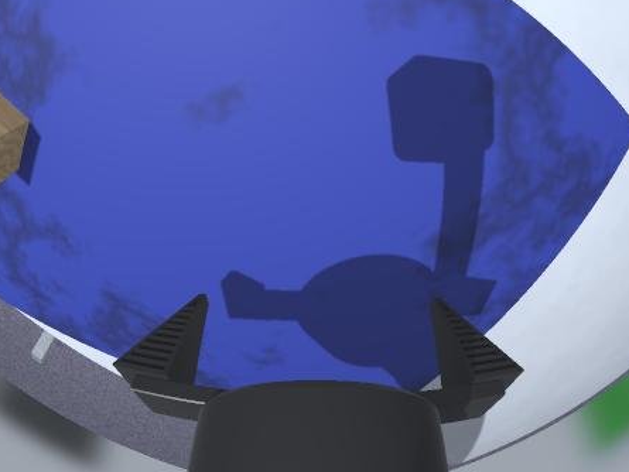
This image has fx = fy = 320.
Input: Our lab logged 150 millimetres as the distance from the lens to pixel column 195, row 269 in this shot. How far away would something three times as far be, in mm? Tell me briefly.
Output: That comes to 450 millimetres.
